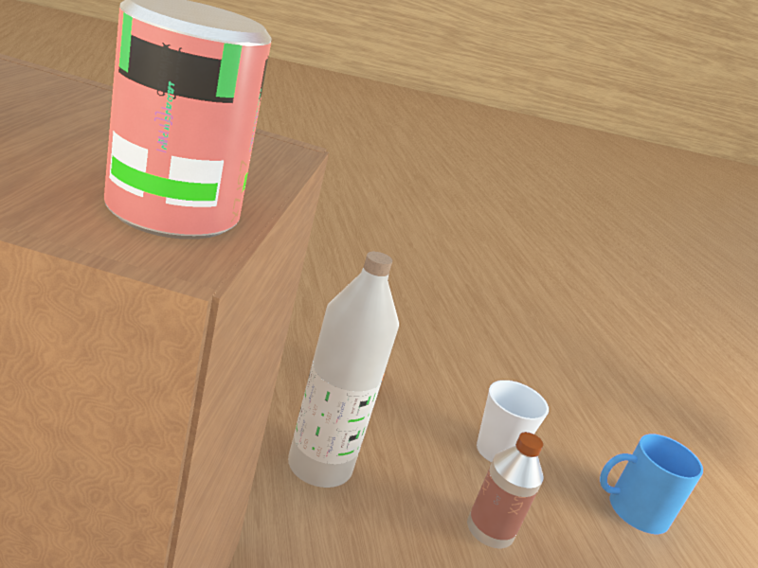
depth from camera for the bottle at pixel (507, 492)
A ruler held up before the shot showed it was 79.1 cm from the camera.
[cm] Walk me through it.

Distance from the camera ≈ 79.1 cm (as stated)
There's nothing to calculate: the depth is 79.1 cm.
